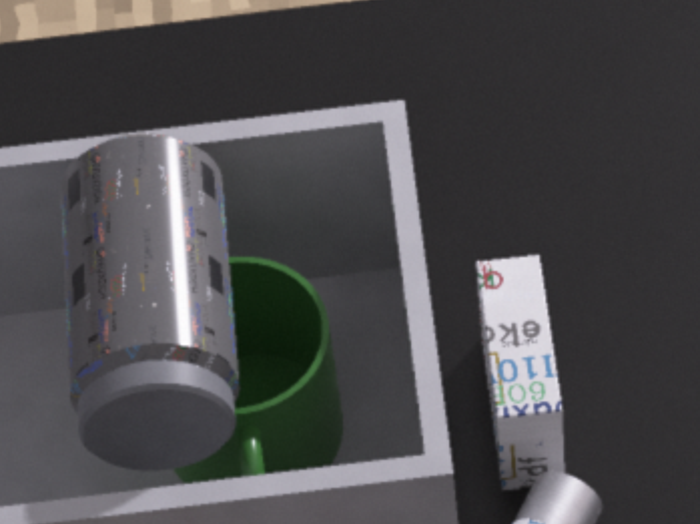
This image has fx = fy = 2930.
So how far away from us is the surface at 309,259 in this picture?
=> approximately 1.42 m
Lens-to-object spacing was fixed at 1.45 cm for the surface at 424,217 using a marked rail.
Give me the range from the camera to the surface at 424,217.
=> That 1.45 cm doesn't fit this picture. I'd estimate 1.45 m.
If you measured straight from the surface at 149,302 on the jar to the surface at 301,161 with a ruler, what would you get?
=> approximately 0.14 m
